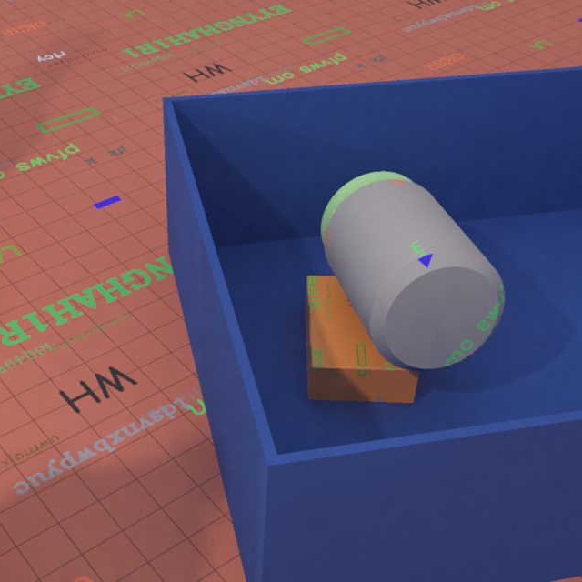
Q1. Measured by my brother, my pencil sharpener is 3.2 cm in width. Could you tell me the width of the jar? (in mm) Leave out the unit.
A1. 72

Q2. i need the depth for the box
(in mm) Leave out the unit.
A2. 545

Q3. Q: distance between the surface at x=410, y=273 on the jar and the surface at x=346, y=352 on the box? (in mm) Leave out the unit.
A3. 86

